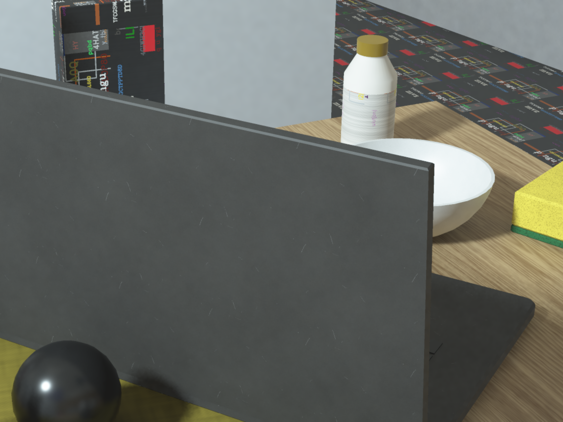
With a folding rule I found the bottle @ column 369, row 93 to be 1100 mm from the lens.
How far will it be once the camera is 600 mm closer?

Going by the figure you gave, it's 500 mm.

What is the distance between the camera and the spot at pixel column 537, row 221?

The depth is 976 mm.

